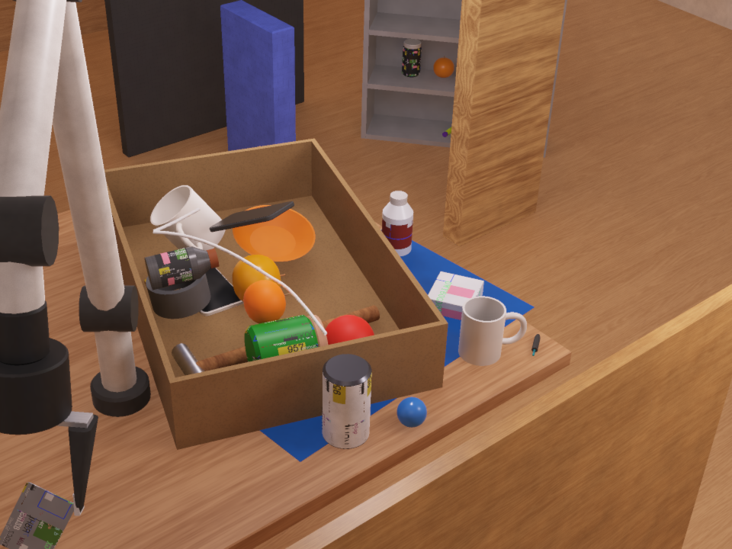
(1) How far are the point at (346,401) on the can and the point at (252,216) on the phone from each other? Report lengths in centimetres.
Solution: 44.1 centimeters
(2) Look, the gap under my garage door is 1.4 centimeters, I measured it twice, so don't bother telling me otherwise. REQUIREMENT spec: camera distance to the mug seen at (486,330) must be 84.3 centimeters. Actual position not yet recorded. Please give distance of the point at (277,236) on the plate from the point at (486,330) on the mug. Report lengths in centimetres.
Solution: 43.8 centimeters
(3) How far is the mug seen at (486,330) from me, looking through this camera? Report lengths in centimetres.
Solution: 156.4 centimeters
